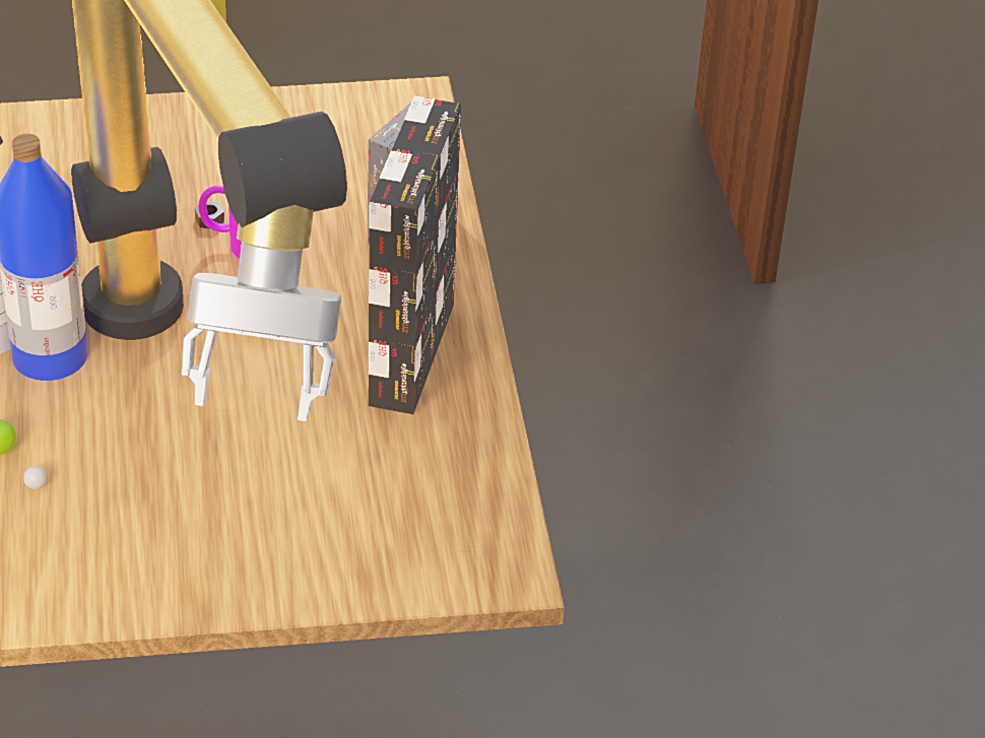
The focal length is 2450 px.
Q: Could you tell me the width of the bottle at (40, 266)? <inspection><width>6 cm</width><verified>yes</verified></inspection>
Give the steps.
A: Real size = 6.0 cm (given)
There's nothing to calculate: the width is 6.0 cm.
